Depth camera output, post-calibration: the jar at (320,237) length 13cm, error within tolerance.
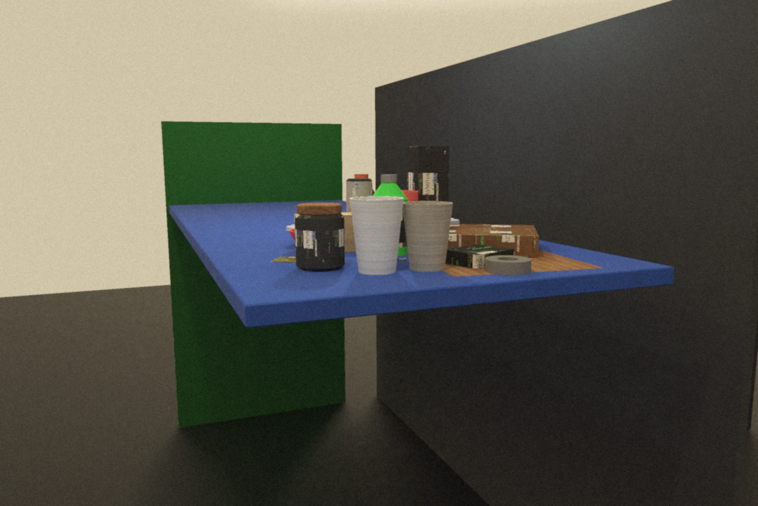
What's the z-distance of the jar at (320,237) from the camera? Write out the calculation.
True size = 13.0 cm (as stated)
Edges: (319, 202), (319, 271)
Apparent size = 271 - 202 = 69 px
Focal length ≈ 620 px
Distance = focal length * true size / apparent size = 620 * 13.0 / 69 = 116.8 cm
